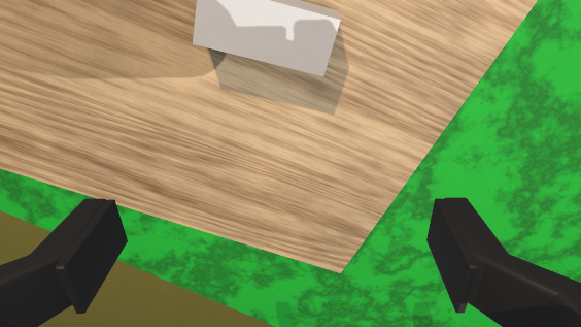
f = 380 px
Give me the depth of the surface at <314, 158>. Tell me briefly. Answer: Estimated at 0.279 m.
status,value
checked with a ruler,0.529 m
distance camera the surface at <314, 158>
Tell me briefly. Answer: 0.529 m, as you mentioned.
